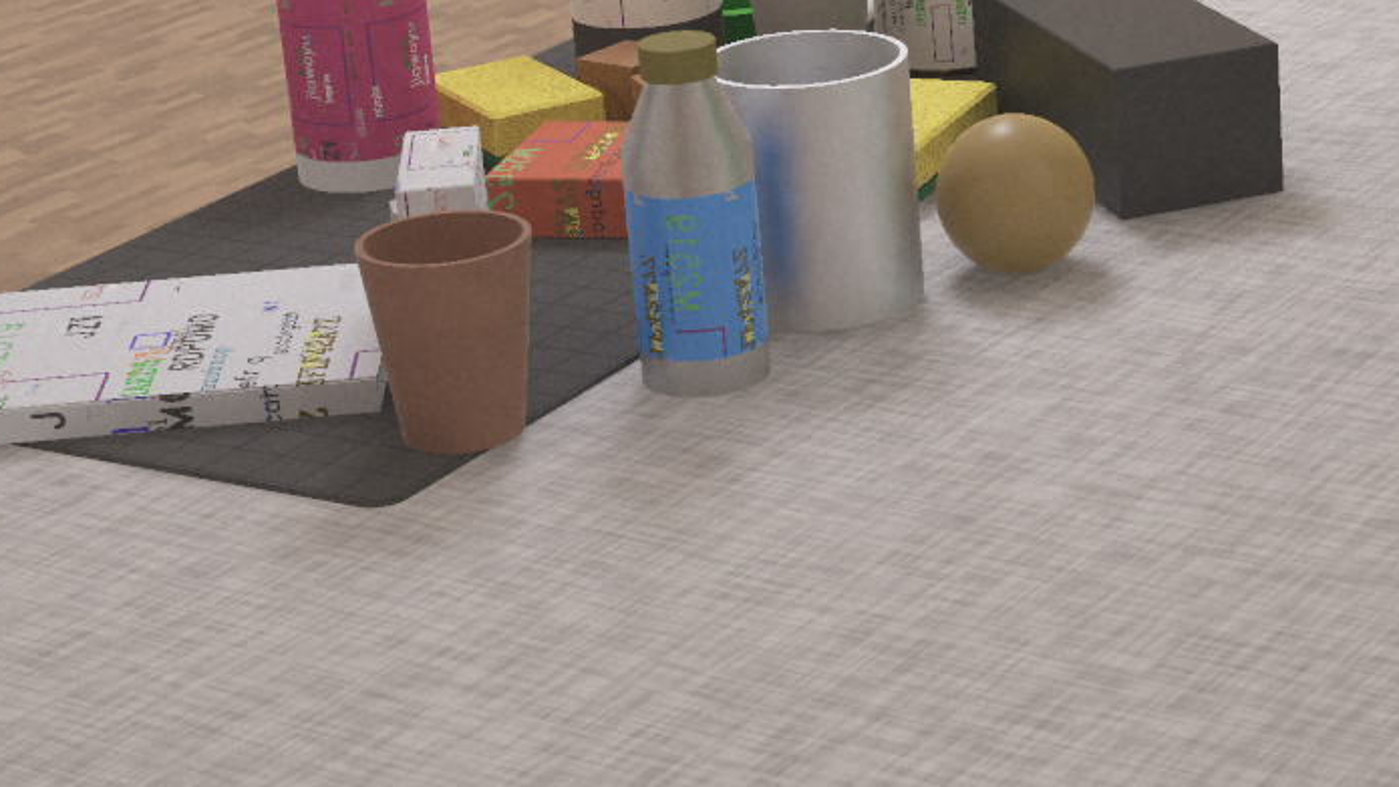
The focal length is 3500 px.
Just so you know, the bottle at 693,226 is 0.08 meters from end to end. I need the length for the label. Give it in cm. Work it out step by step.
Real size ≈ 8.0 cm (from the question)
Answer: 8.0 cm
